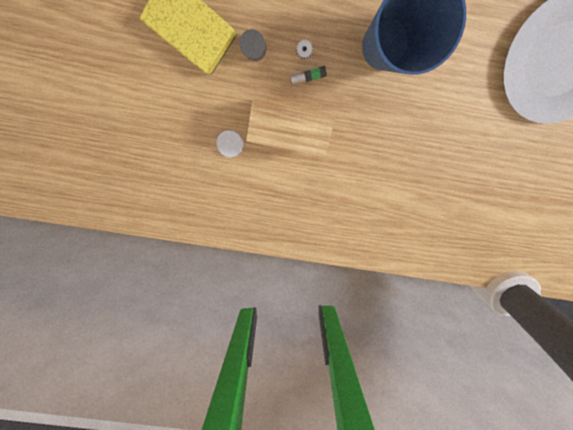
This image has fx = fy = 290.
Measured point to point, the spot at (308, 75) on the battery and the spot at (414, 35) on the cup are 14.4 cm apart.
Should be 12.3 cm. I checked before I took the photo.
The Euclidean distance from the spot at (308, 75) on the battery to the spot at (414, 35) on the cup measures 12.3 cm.
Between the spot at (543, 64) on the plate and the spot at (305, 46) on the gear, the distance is 28.5 cm.
